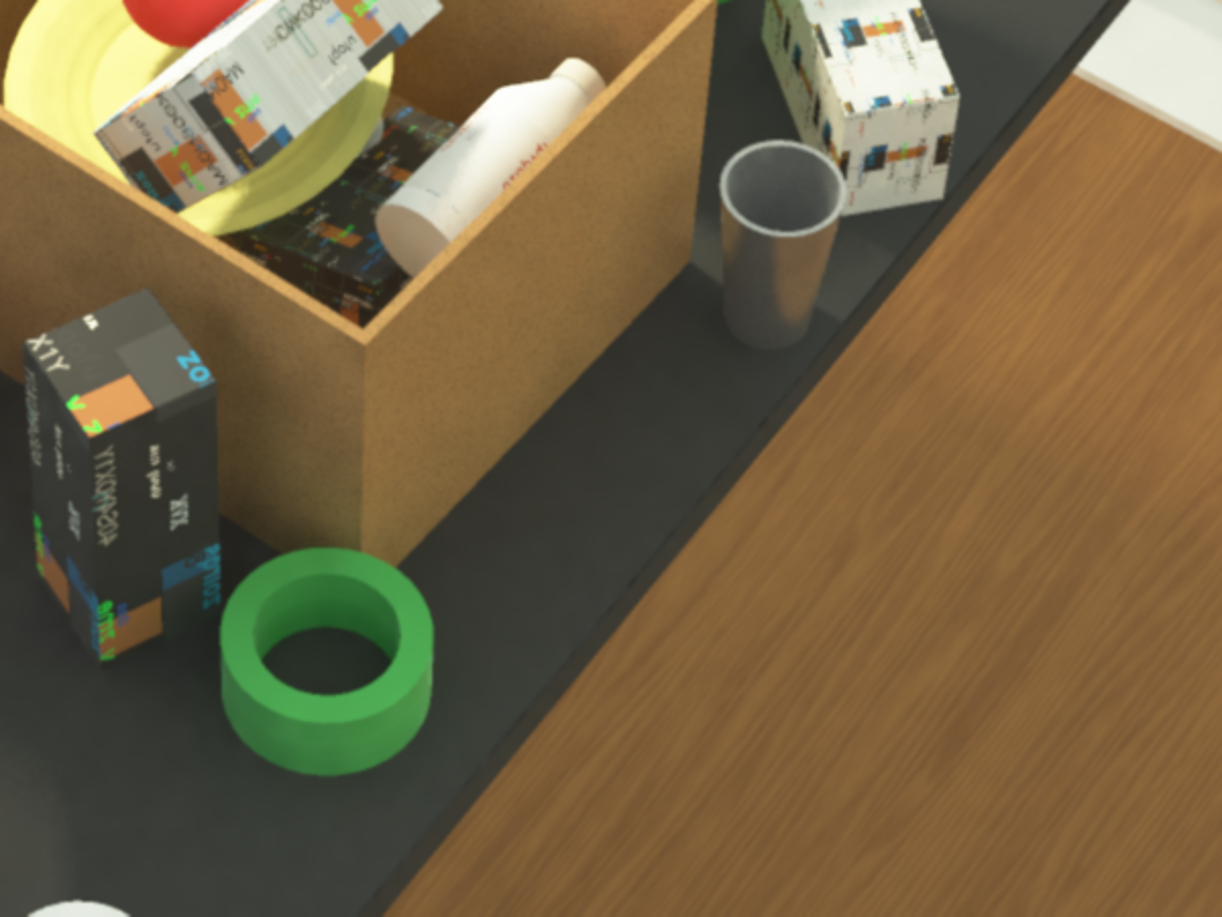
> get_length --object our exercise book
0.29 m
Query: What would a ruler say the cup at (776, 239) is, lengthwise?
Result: I make the cup at (776, 239) about 0.12 m.
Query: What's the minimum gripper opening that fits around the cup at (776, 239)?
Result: It measures about 0.06 m.
